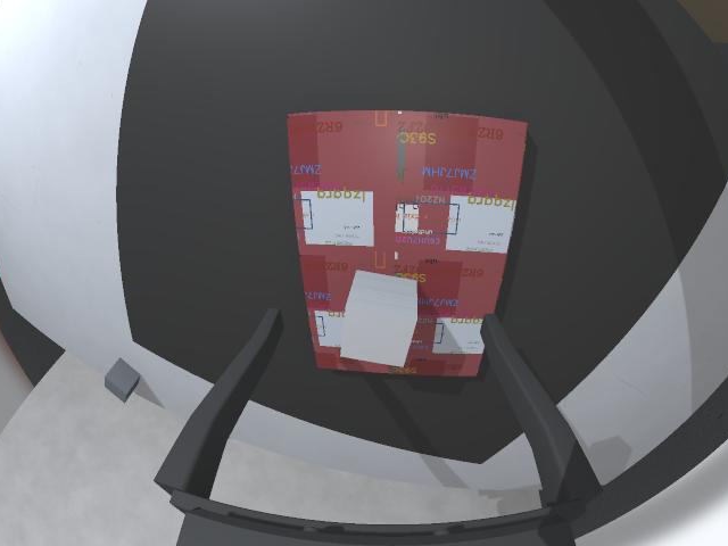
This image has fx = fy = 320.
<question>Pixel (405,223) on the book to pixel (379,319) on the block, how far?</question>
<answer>About 0.052 m</answer>
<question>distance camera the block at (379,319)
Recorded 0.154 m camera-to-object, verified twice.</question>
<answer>0.154 m</answer>
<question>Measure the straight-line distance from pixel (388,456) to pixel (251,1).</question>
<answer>About 0.409 m</answer>
